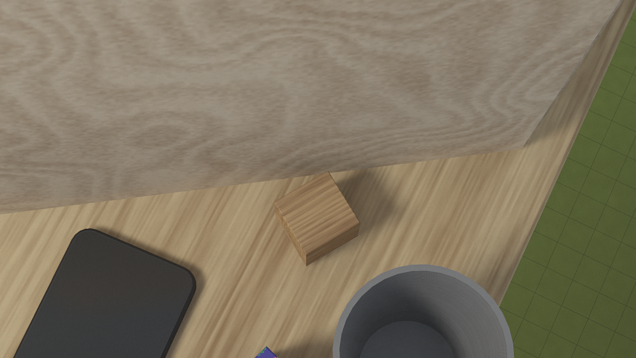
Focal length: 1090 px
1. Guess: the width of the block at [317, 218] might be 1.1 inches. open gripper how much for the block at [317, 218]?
1.4 inches
